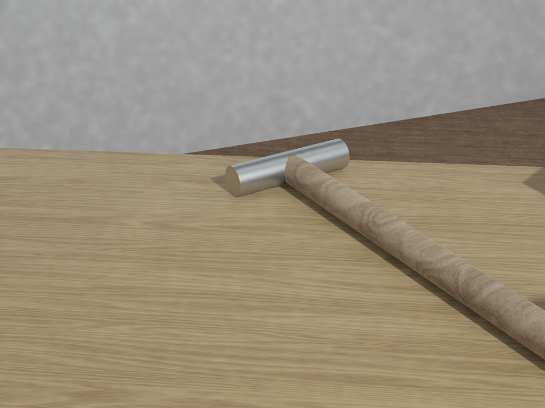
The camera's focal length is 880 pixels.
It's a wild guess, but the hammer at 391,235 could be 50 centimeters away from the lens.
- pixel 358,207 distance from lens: 66.8 centimeters.
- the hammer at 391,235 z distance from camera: 63.4 centimeters.
